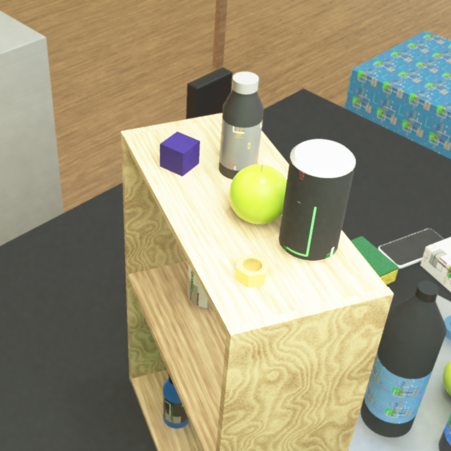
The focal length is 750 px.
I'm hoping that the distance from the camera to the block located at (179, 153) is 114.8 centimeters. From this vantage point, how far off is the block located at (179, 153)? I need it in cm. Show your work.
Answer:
Real size ≈ 5.5 cm
Edges: (159, 145), (198, 161)
Size in pixels = √((198 − 159)² + (161 − 145)²) = 42 px
Depth = focal length × real size ÷ size in pixels = 750 × 5.5 ÷ 42 = 98.2 cm
